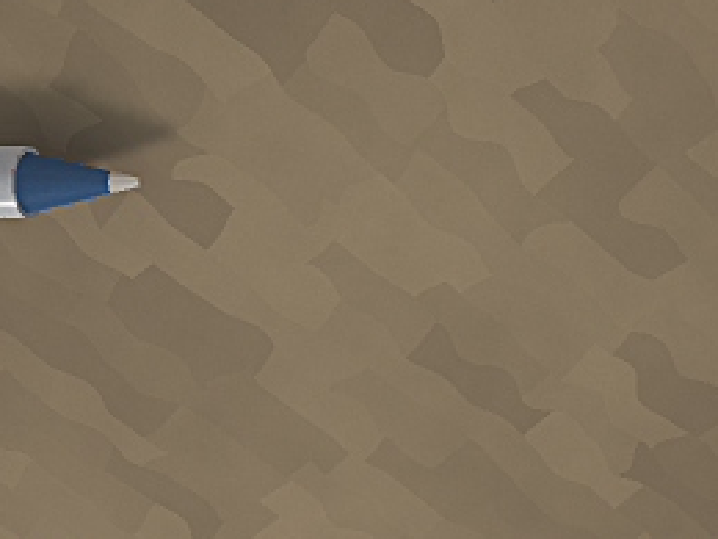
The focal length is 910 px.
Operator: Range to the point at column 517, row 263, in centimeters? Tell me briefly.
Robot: Close to 20.6 cm.
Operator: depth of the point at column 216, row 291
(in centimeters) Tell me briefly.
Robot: It's 21.7 cm away.
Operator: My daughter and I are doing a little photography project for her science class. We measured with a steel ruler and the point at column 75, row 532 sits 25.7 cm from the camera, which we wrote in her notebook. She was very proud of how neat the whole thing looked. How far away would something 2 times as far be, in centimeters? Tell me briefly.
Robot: That comes to 51.4 cm.
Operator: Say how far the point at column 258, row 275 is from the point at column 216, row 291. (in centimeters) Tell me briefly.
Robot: It comes to 1.1 cm.
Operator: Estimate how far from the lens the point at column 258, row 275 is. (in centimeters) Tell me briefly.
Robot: It's 21.4 cm away.
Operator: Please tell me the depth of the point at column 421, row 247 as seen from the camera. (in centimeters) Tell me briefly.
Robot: 20.6 cm from the camera.
